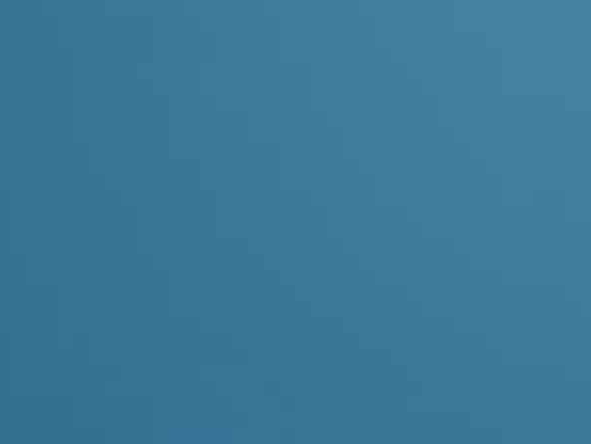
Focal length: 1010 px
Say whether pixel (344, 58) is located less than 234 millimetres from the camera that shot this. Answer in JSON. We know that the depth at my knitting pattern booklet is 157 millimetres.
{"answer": true}
